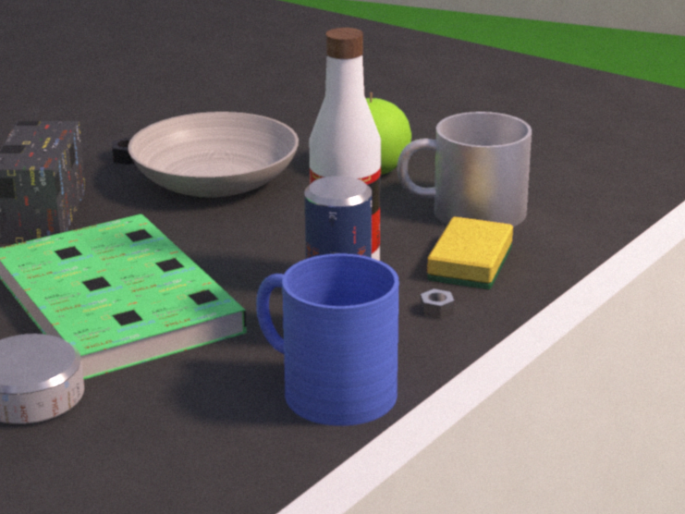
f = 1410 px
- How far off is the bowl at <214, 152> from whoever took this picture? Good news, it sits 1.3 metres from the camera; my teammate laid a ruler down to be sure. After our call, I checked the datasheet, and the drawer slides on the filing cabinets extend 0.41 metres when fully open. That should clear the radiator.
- 1.3 metres
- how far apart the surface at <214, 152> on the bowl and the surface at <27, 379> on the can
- 0.439 metres
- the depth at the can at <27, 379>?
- 0.907 metres
